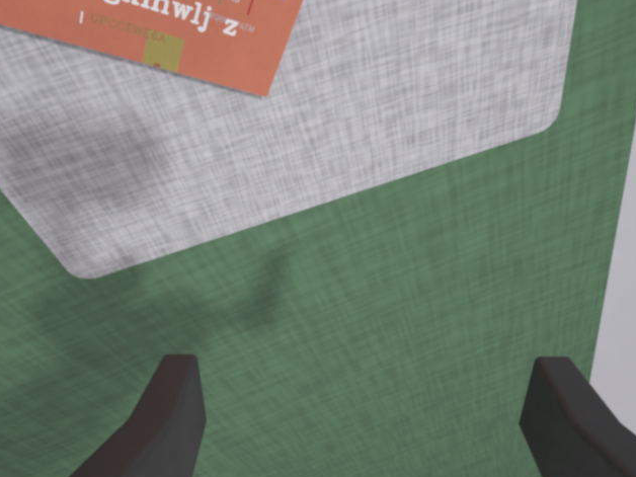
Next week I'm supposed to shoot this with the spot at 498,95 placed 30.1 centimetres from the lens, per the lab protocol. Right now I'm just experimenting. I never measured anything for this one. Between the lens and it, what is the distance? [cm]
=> About 29.4 centimetres.
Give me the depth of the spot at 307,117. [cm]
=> 27.2 centimetres from the camera.
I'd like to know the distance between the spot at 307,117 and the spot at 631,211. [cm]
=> The distance is about 186.3 centimetres.
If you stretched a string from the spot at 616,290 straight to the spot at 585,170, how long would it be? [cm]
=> Straight line: 205.8 centimetres.
